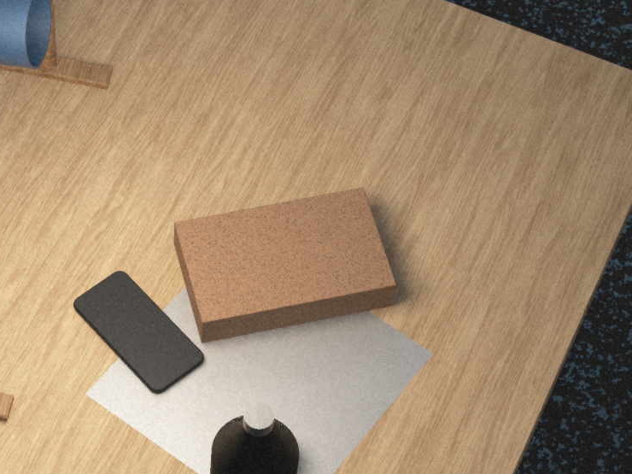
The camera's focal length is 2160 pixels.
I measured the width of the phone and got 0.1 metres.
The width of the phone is 0.1 metres.
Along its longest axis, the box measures 0.31 metres.
